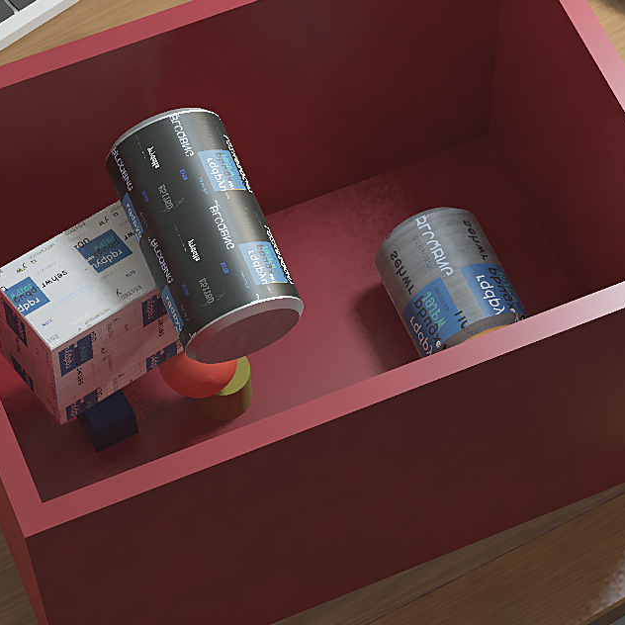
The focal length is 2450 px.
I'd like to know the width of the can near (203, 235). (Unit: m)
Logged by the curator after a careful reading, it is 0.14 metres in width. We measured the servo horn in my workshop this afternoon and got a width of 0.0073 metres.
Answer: 0.14 metres wide.
